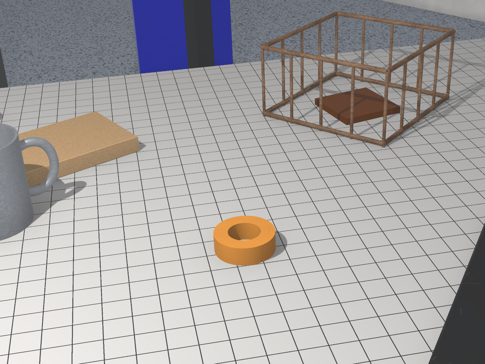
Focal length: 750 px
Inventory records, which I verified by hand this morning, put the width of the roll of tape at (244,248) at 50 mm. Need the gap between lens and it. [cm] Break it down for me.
Actual size = 5.0 cm, as given
Edges: (214, 240), (275, 240)
Apparent size = 275 - 214 = 61 px
Distance = focal length · actual size / apparent size = 750 · 5.0 / 61 = 61.5 cm
